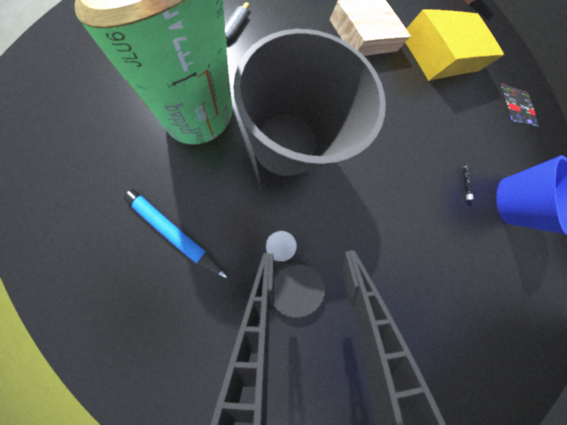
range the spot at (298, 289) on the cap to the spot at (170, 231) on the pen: 9.4 centimetres
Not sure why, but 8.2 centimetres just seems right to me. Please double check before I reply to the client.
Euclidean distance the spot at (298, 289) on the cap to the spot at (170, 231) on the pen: 9.4 centimetres
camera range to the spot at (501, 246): 21.8 centimetres
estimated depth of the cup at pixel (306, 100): 16.4 centimetres
